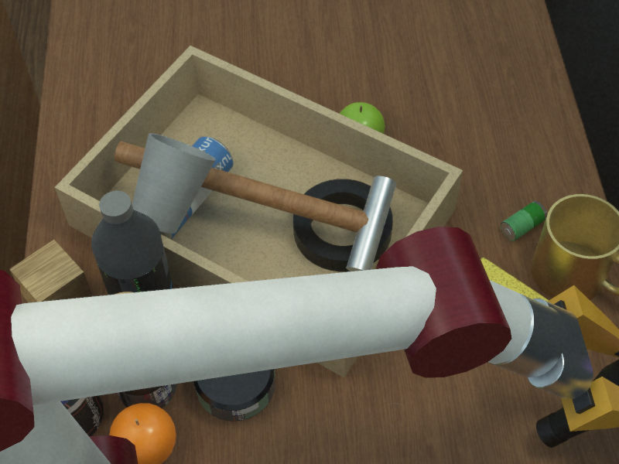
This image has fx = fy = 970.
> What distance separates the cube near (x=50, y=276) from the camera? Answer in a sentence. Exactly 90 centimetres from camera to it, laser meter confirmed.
Measured from the camera, the cube near (x=50, y=276) is 90 centimetres away.
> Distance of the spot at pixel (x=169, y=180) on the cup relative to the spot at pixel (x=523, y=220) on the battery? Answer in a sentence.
The straight-line distance between the spot at pixel (x=523, y=220) on the battery and the spot at pixel (x=169, y=180) on the cup is 34.9 centimetres.
